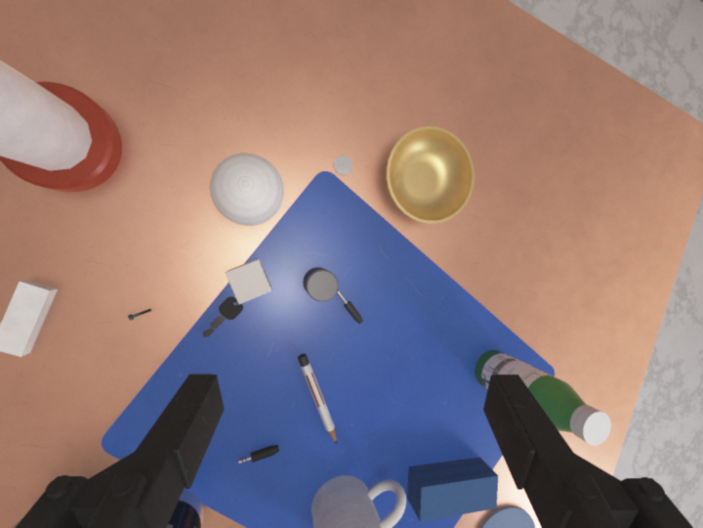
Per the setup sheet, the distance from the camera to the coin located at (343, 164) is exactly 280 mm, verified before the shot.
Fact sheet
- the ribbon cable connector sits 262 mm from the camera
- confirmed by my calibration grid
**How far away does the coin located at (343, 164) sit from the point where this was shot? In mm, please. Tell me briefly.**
280 mm, as you mentioned.

